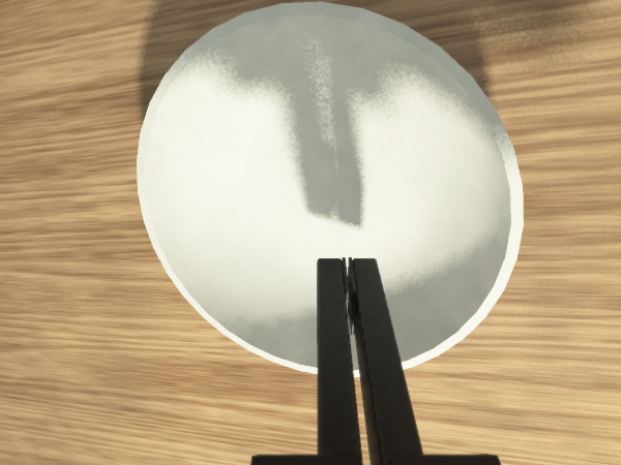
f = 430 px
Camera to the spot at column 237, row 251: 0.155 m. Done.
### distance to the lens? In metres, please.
0.155 metres

